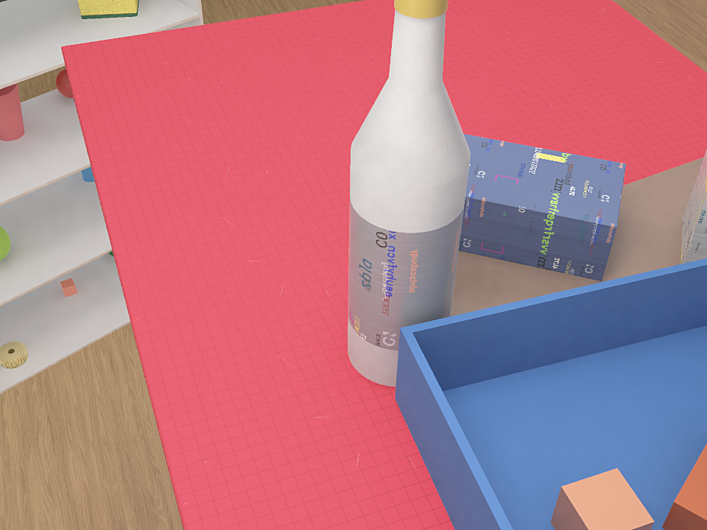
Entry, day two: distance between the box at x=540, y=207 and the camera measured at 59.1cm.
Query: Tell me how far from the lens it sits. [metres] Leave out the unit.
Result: 0.591
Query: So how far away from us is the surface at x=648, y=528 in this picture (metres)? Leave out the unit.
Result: 0.433
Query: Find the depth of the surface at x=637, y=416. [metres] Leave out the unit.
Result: 0.521
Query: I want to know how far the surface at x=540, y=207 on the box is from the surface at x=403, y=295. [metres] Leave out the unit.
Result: 0.155
